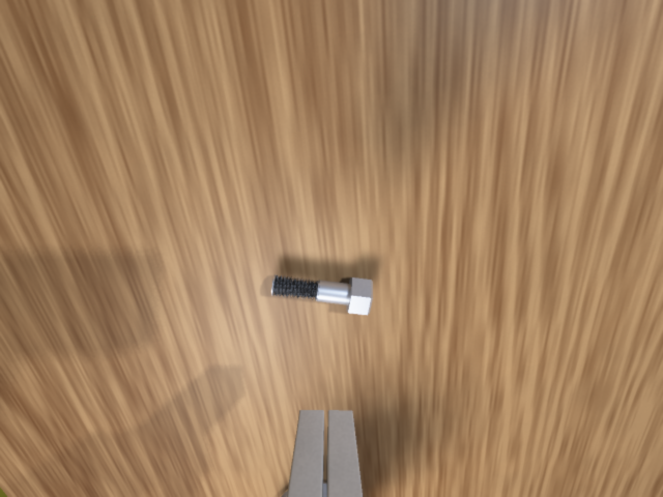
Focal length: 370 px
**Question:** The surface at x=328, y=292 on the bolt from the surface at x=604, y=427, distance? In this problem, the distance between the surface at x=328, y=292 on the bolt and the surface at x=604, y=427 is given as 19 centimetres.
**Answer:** 19 centimetres.

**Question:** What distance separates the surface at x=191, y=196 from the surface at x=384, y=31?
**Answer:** 10 centimetres.

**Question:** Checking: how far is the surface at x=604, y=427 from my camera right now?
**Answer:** 21.7 centimetres.

